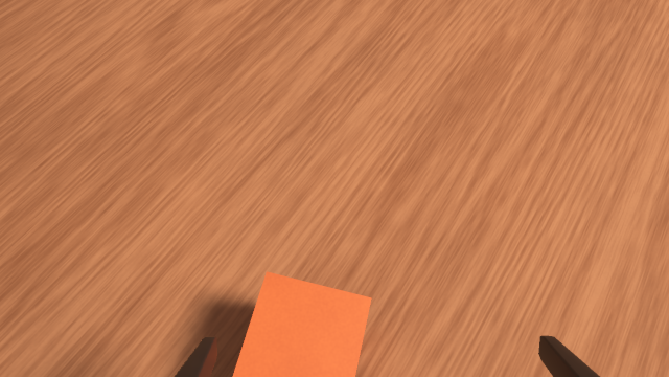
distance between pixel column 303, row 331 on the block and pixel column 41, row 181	4 inches
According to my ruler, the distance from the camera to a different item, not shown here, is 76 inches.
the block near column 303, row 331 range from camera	5 inches
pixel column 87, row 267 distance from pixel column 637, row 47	9 inches
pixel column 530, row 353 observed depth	6 inches
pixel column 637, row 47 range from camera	9 inches
